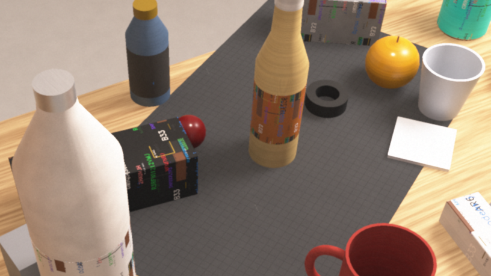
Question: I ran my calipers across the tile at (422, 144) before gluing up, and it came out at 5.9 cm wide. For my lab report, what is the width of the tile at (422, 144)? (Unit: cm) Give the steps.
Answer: Actual span ≈ 5.9 cm (given)
Answer: 5.9 cm
